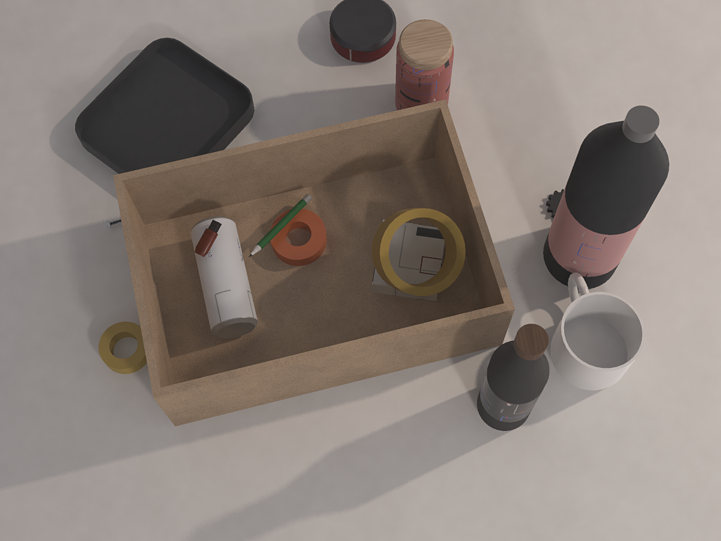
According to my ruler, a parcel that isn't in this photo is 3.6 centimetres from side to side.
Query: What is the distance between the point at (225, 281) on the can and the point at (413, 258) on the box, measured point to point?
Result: 21.6 centimetres
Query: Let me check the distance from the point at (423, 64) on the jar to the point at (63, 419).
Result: 56.8 centimetres
